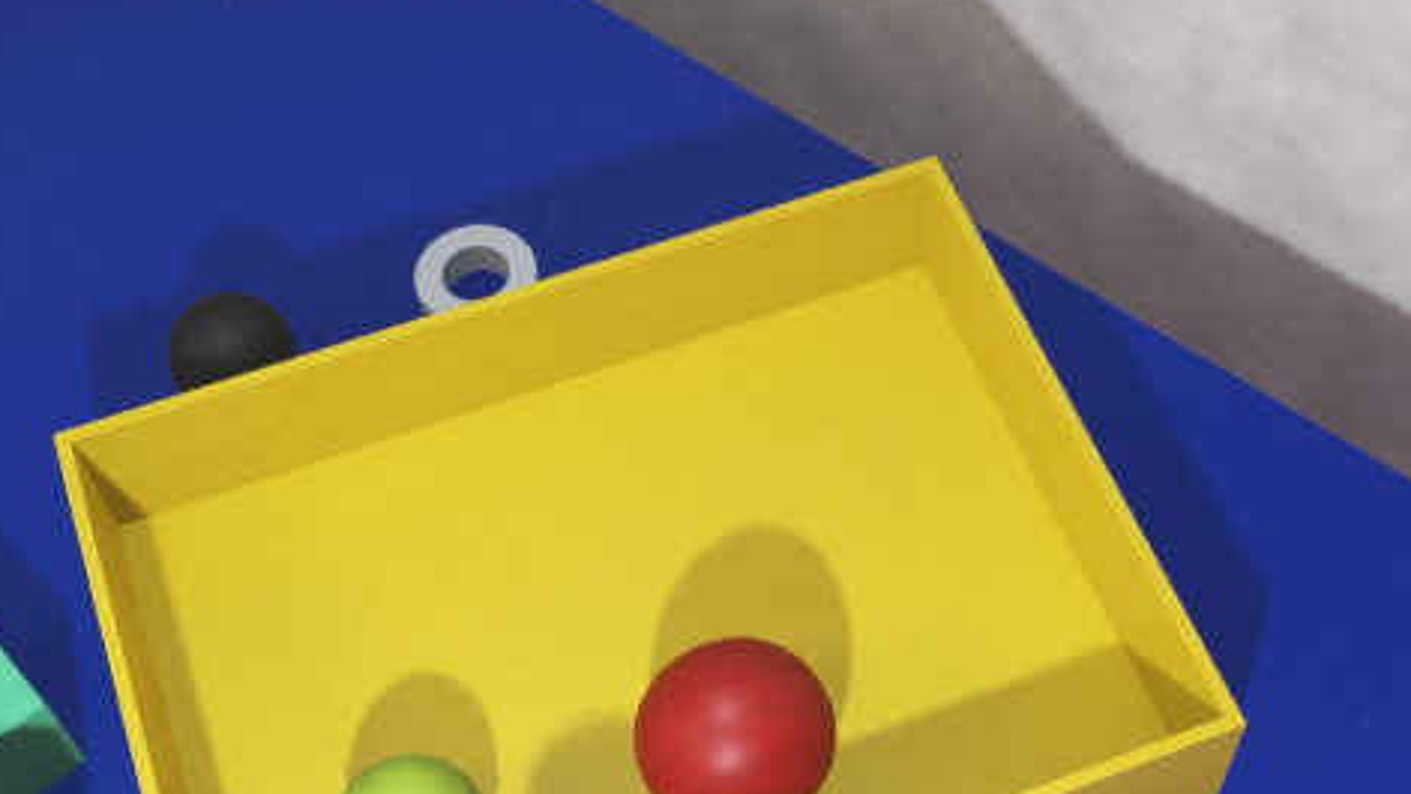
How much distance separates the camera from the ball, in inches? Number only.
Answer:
36.9
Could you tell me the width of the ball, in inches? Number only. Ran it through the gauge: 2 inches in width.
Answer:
2
